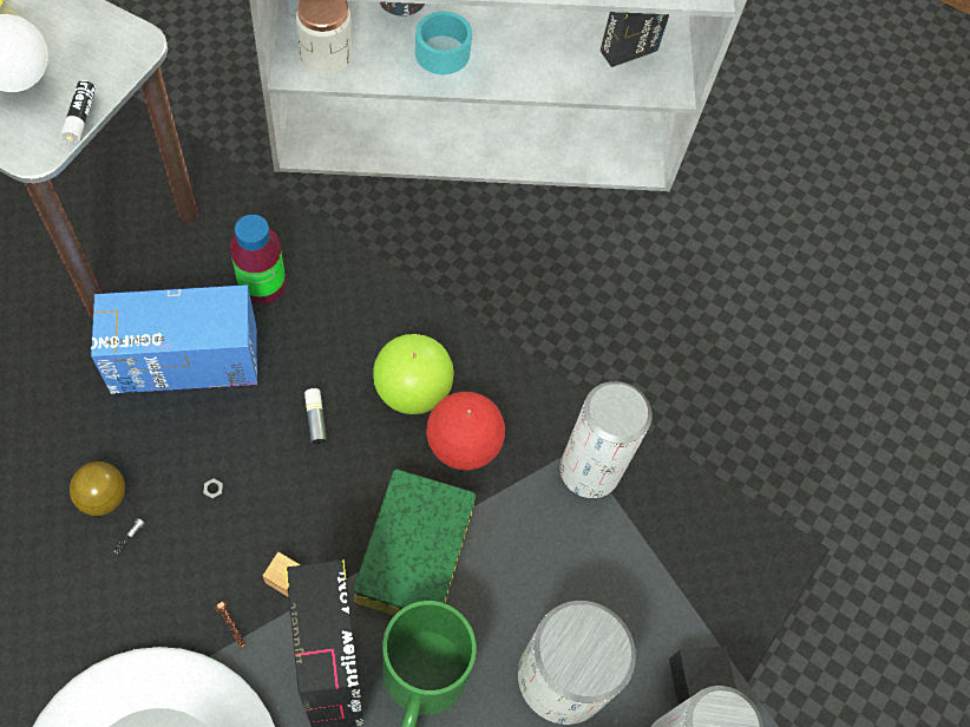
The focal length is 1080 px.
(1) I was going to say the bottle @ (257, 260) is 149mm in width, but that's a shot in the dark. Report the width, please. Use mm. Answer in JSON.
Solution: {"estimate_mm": 44}
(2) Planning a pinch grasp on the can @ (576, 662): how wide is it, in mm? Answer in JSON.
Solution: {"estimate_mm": 70}
